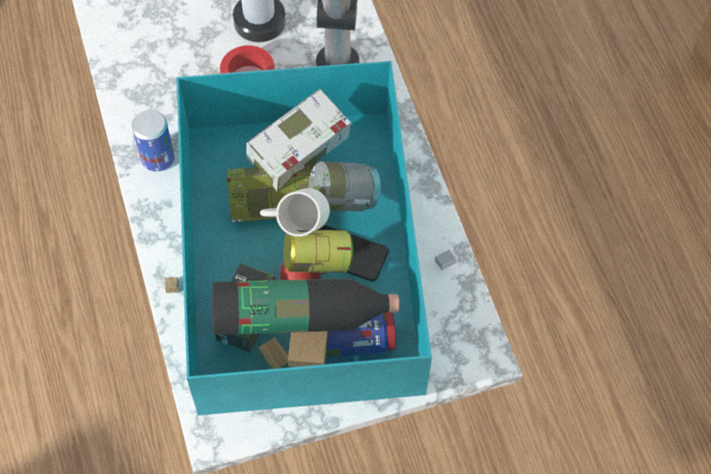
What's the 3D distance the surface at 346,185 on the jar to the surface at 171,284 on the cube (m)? 0.37
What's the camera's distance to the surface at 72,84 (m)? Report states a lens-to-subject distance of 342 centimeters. 3.42
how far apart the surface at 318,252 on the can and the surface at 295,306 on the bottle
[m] 0.15
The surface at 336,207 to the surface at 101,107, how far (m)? 0.56
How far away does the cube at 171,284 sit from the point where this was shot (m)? 2.24
